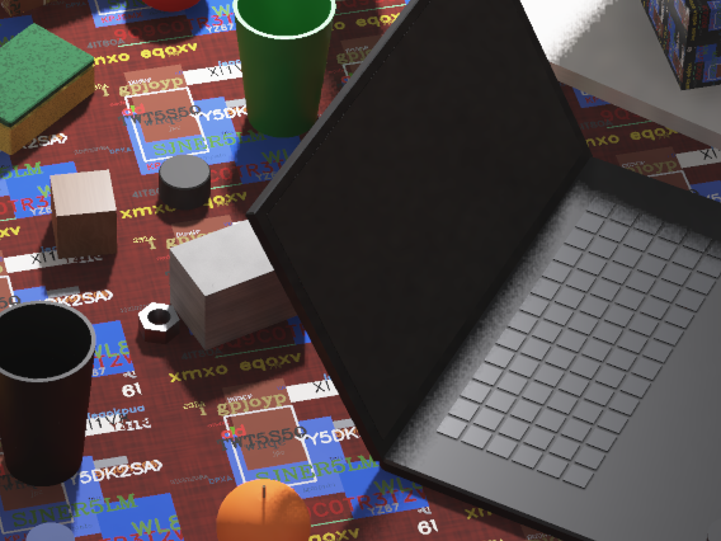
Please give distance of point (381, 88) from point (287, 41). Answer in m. ~0.17 meters
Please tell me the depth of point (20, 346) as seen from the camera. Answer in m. Estimated at 2.7 meters.
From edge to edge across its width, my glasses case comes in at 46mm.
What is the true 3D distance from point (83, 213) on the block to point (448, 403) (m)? Roughly 0.3 meters in a straight line.
